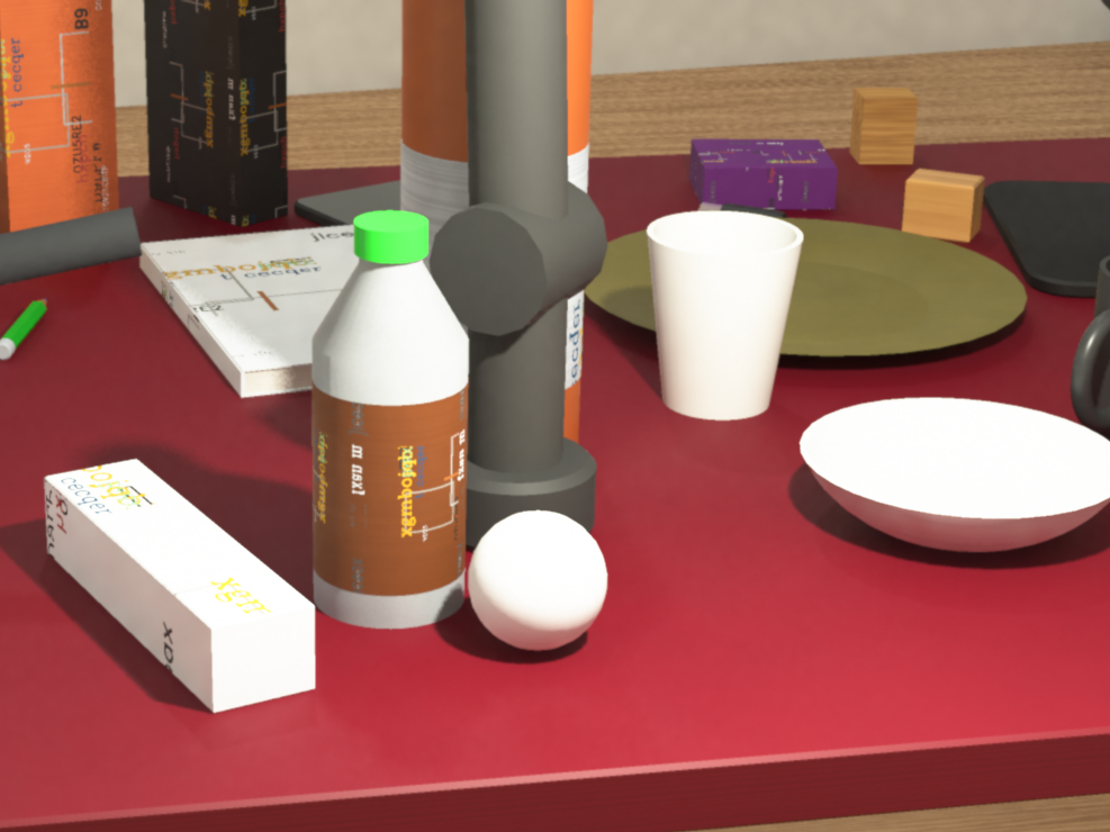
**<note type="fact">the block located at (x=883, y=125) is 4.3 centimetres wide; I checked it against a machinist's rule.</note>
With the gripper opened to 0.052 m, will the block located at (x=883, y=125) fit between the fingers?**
Yes

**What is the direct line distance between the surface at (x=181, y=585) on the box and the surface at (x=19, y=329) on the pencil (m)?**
~0.414 m

